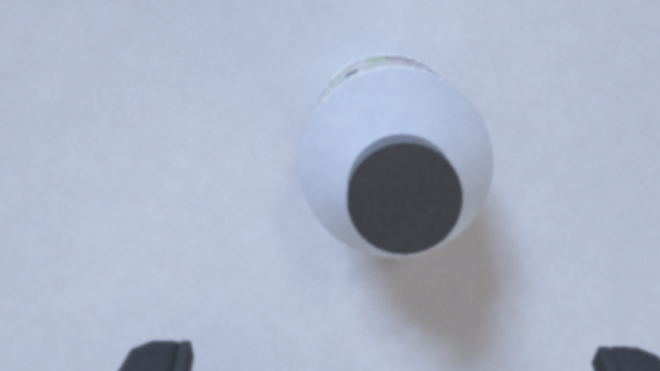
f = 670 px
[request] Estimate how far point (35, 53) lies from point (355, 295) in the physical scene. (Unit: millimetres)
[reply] About 183 millimeters apart.
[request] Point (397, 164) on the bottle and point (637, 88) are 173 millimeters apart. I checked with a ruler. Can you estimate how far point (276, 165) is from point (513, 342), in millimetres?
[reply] 142 millimeters
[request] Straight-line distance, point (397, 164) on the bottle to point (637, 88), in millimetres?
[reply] It comes to 173 millimeters.
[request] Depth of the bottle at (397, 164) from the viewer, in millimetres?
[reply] 172 millimeters from the camera.
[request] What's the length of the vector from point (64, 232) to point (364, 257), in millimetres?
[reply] Straight line: 142 millimeters.
